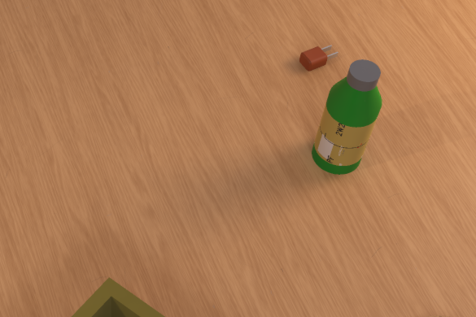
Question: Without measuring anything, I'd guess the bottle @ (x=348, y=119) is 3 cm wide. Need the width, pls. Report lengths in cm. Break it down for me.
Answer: Distance from the camera ≈ 85.6 cm
Endpoints: (324, 108), (374, 124)
Size in pixels = √((374 - 324)² + (124 - 108)²) = 52 px
Focal length ≈ 850 px
True size = distance from the camera · size in pixels / focal length = 85.6 · 52 / 850 = 5.2 cm
